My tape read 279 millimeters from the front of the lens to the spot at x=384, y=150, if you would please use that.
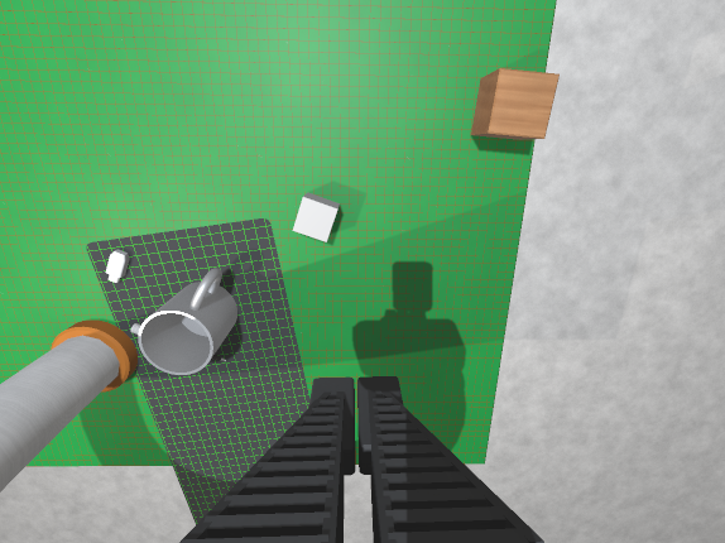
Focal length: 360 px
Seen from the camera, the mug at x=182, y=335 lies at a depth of 313 millimeters.
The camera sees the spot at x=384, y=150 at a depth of 279 millimeters.
